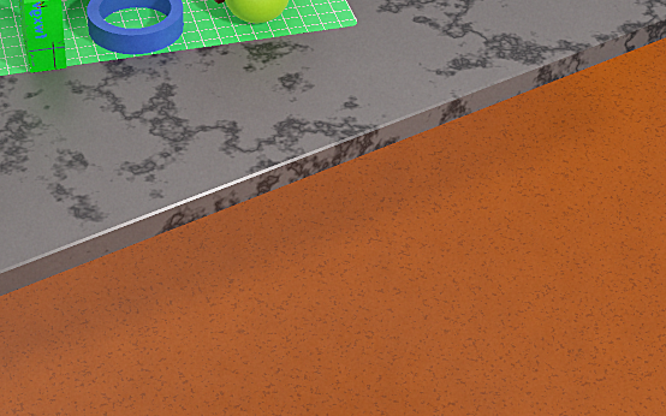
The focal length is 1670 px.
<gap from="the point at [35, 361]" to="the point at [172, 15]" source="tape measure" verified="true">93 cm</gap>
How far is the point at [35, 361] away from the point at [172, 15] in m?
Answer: 0.93
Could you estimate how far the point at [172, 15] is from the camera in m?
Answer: 1.72
